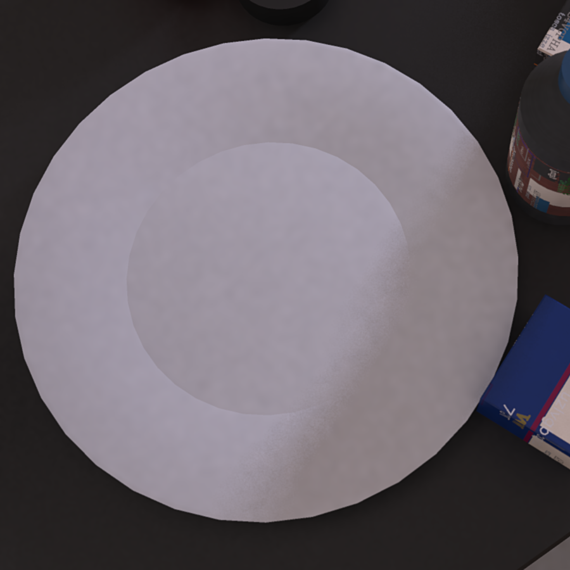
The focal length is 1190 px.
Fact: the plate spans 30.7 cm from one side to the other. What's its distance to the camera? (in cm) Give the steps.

Real size ~ 30.7 cm (your figure)
Opposite edges: (15, 310), (516, 249)
Apparent size = sqrt((516 - 15)**2 + (310 - 249)**2) = 505 px
Depth = focal length * real size / apparent size = 1190 * 30.7 / 505 = 72.3 cm
